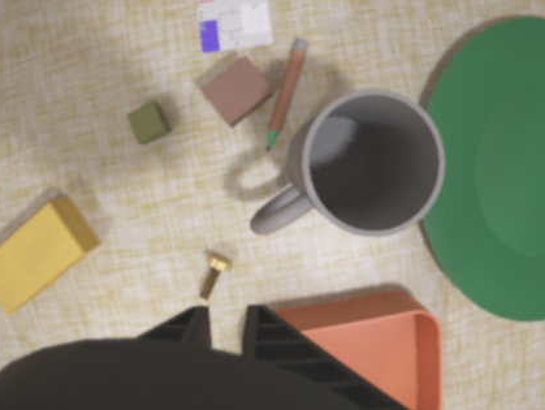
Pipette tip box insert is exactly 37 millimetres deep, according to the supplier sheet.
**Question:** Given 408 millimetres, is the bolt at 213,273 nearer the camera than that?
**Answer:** yes

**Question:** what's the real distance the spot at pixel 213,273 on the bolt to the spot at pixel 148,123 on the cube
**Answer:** The spot at pixel 213,273 on the bolt and the spot at pixel 148,123 on the cube are 116 millimetres apart.

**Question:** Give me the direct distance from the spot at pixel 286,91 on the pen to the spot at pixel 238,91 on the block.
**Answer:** The distance from the spot at pixel 286,91 on the pen to the spot at pixel 238,91 on the block is 41 millimetres.

